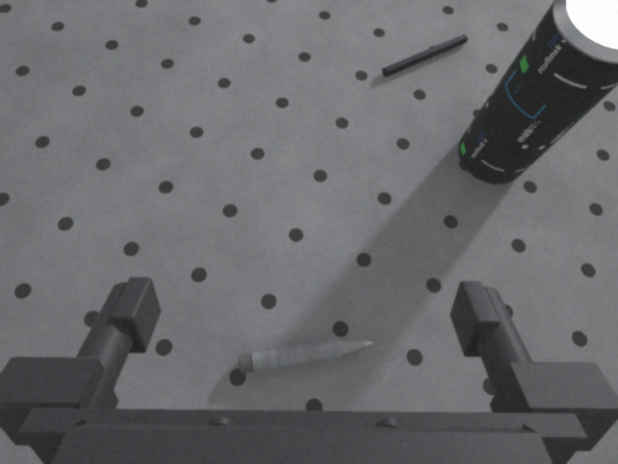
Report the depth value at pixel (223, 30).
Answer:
The depth is 363 millimetres.
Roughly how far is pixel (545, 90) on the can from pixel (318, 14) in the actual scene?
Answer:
About 222 millimetres.
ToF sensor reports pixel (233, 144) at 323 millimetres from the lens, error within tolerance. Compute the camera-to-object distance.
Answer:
The stated value is 323 millimetres.
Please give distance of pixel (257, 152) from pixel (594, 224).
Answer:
Straight line: 258 millimetres.
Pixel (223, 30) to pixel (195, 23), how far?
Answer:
It comes to 25 millimetres.
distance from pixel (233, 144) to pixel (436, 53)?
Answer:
It comes to 191 millimetres.
